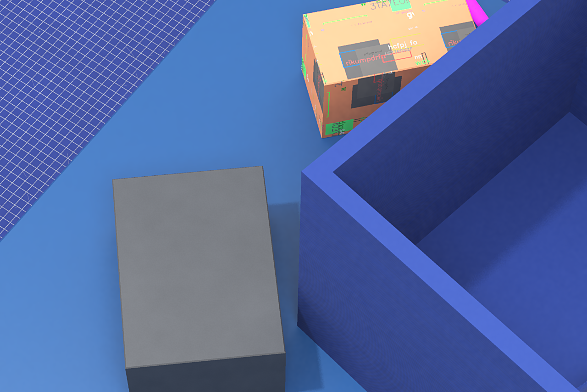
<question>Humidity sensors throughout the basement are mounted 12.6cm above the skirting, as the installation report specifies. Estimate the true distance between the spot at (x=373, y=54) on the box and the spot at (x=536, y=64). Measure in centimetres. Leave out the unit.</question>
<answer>13.5</answer>
